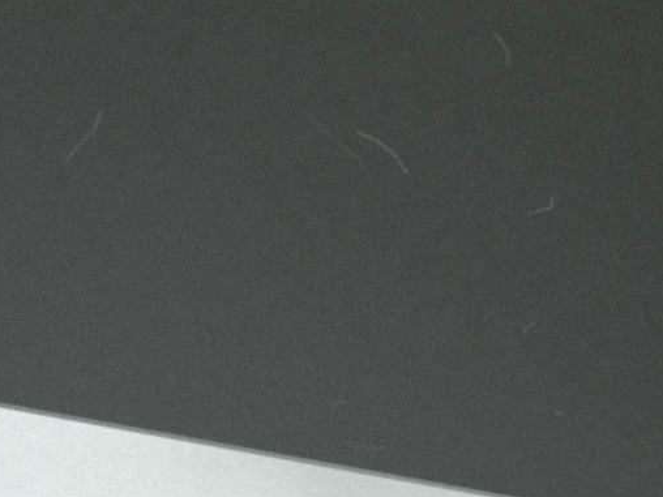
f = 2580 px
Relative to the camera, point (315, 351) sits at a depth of 0.208 m.
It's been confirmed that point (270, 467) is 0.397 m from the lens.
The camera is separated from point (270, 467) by 0.397 m.
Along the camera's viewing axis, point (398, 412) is 0.214 m out.
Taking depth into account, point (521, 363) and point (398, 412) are 0.011 m apart.
